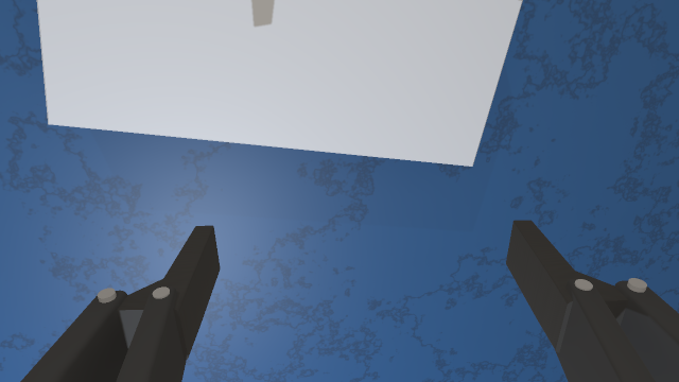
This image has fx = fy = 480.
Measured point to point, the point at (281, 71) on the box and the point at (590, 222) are 260mm apart.
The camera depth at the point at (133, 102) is 227mm.
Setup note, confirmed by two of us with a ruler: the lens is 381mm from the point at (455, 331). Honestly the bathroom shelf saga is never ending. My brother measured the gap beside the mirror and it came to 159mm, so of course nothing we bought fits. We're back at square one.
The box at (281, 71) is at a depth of 232mm.
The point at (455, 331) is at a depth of 381mm.
